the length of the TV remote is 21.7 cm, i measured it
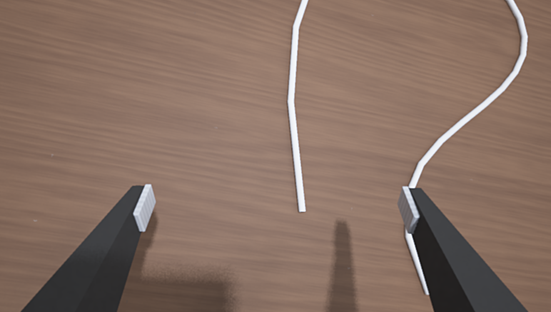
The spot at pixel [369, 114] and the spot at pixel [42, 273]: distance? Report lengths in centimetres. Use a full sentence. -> The straight-line distance between the spot at pixel [369, 114] and the spot at pixel [42, 273] is 19.1 cm.
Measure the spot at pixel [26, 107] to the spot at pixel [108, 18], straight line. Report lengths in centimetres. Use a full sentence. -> Taking depth into account, the spot at pixel [26, 107] and the spot at pixel [108, 18] are 6.4 cm apart.
